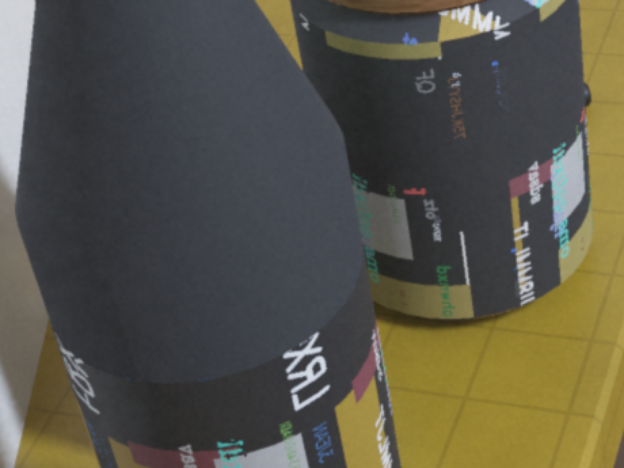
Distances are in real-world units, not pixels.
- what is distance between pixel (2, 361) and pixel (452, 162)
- Approximately 5.2 in.
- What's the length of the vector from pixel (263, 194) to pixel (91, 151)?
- Approximately 1.1 in.
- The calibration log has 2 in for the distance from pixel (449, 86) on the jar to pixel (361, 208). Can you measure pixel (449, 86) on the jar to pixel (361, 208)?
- 2 in.
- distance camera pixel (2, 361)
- Approximately 16.7 in.
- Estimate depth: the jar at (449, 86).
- Approximately 15.3 in.
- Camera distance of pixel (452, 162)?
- Approximately 15.8 in.
